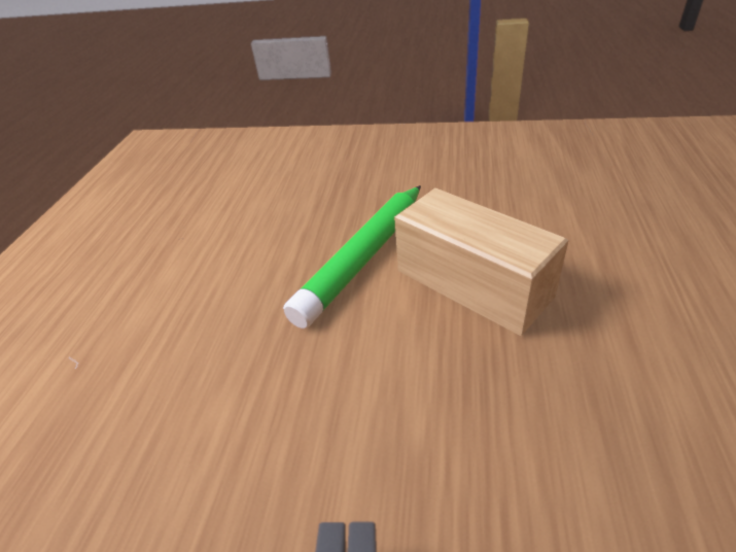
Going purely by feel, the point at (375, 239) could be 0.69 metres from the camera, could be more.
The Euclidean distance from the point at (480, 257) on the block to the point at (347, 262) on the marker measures 0.07 metres.
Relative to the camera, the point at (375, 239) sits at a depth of 0.25 metres.
